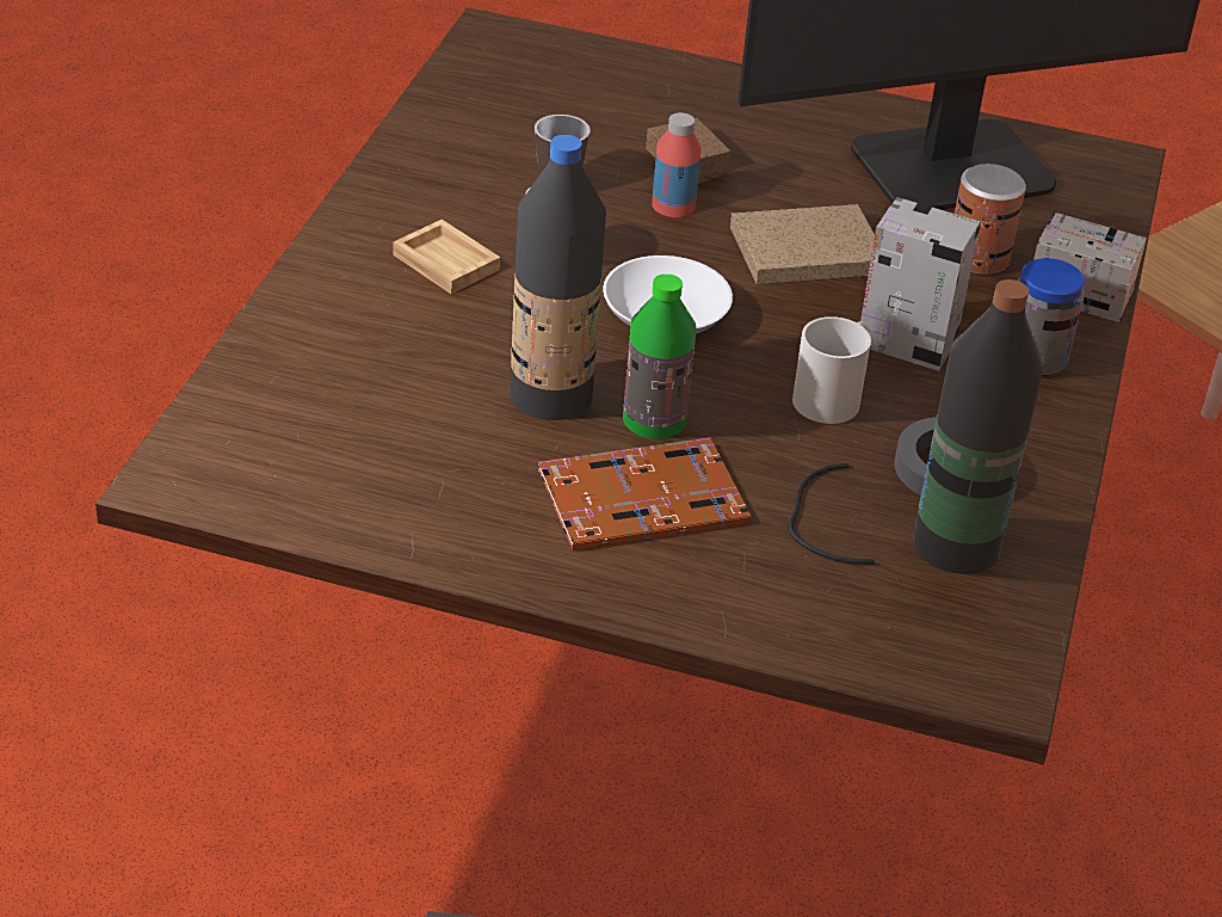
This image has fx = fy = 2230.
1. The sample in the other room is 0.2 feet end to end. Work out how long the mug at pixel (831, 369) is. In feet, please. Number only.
0.4
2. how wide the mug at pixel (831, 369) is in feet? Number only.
0.2
